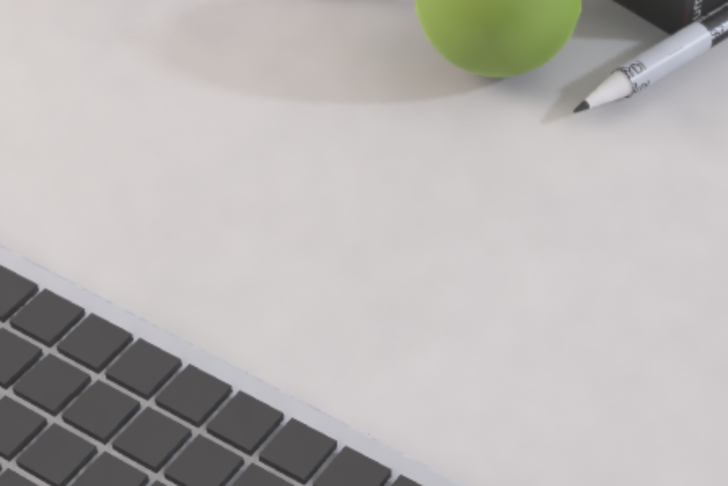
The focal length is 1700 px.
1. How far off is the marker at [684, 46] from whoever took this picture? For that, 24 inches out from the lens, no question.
24 inches
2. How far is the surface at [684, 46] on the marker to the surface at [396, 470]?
about 8.5 inches
